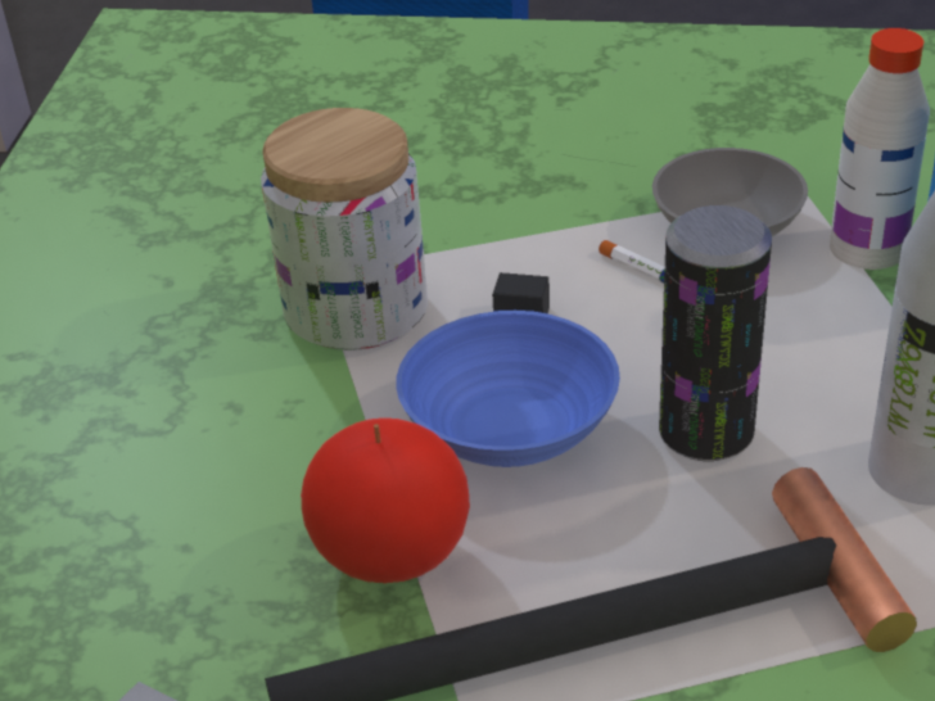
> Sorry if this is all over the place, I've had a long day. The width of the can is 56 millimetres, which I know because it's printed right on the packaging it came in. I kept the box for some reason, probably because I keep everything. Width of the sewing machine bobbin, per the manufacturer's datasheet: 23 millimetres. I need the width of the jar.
93 millimetres
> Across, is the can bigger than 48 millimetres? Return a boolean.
true
